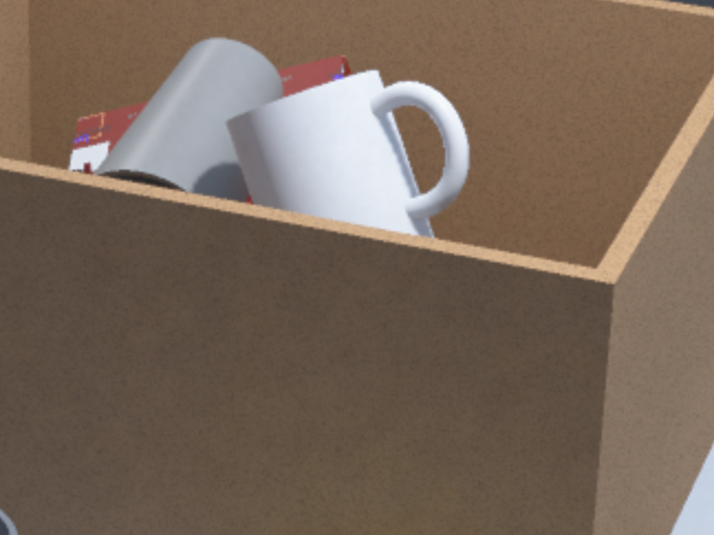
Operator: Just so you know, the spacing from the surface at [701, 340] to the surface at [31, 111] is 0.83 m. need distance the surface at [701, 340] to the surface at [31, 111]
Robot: Using the given value, 0.83 m.
